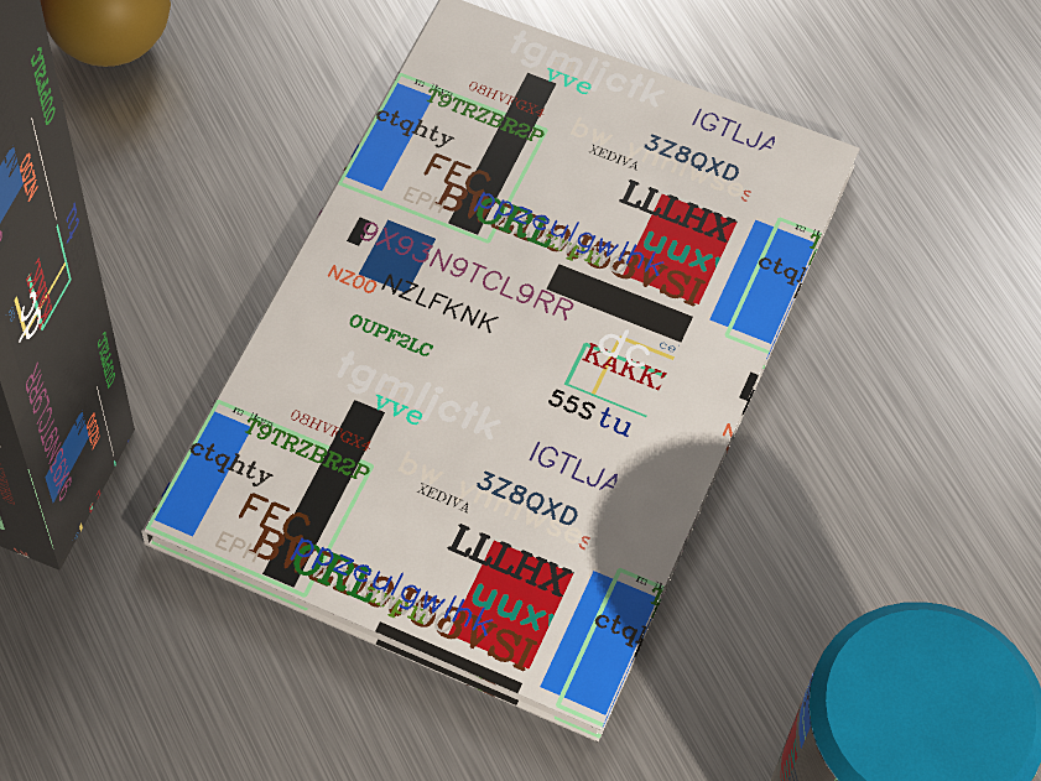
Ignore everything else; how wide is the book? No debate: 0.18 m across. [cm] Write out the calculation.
True size = 18.0 cm (as stated)
So the width is 18.0 cm.
